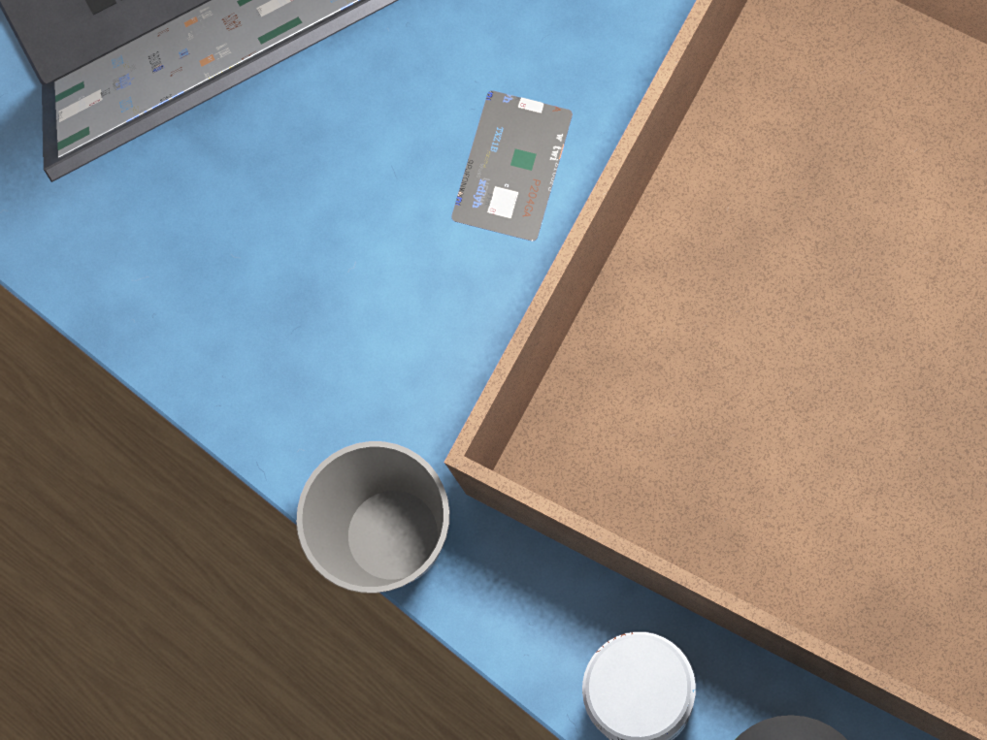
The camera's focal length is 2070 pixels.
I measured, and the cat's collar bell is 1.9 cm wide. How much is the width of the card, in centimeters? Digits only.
5.3

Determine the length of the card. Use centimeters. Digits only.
8.6

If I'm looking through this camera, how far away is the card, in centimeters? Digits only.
126.1

